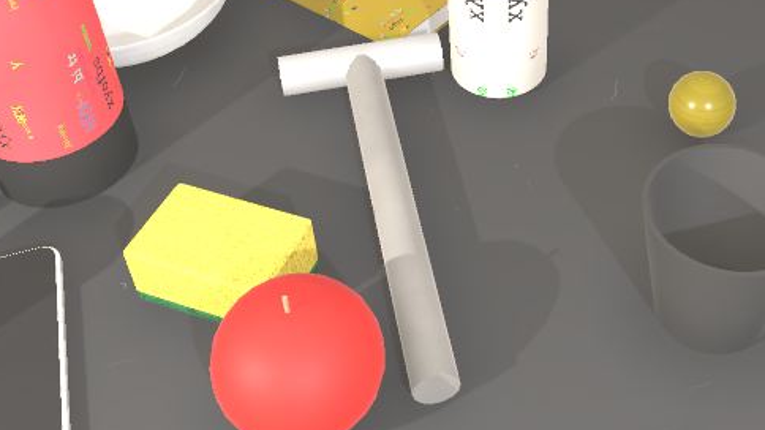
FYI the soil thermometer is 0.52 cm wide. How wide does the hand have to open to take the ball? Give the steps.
Distance ≈ 65.4 cm
Edge pixels: (679, 81), (725, 126)
Apparent span = √((725 - 679)² + (126 - 81)²) = 64 px
Focal length ≈ 1040 px
Actual span = distance × apparent span / focal length = 65.4 × 64 / 1040 = 4.0 cm
